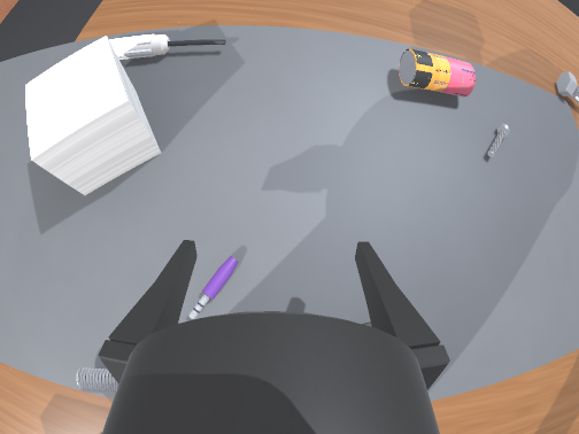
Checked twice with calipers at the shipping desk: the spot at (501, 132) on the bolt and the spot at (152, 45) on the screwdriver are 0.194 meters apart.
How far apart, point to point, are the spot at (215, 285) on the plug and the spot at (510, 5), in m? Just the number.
0.368
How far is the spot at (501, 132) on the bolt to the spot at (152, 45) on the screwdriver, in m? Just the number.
0.194
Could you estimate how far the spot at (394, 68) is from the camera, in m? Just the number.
0.146
